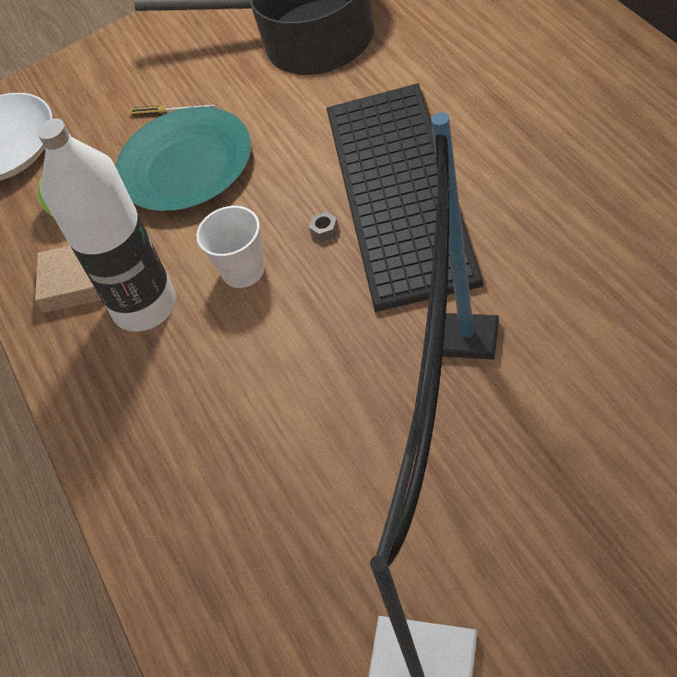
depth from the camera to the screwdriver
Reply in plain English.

Roughly 1.546 meters from the viewpoint.

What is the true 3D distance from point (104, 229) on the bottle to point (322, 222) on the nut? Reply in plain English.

Just about 0.31 meters.

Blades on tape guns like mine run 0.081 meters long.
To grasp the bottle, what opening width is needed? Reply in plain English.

0.085 meters

